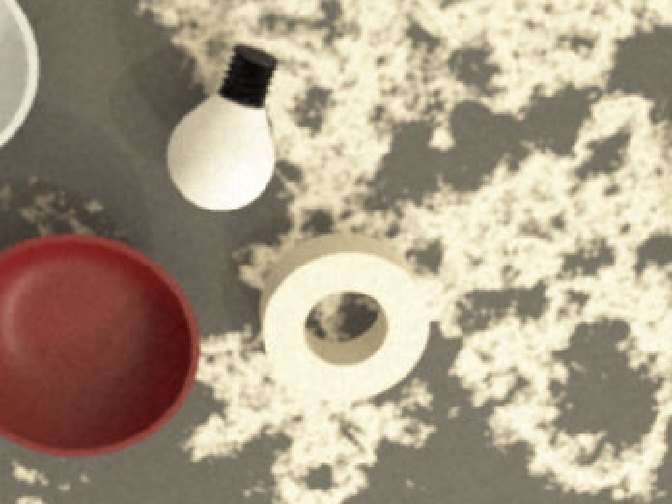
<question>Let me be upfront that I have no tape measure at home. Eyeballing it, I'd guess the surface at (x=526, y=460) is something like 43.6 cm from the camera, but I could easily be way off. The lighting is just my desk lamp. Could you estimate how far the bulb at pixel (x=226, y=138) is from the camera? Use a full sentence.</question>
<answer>The camera sees the bulb at pixel (x=226, y=138) at a depth of 38.8 cm.</answer>
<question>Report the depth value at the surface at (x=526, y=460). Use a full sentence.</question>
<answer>The surface at (x=526, y=460) sits 49.7 cm from the camera.</answer>
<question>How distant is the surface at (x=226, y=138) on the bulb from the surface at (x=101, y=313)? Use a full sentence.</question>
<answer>Measured point to point, the surface at (x=226, y=138) on the bulb and the surface at (x=101, y=313) are 9.7 cm apart.</answer>
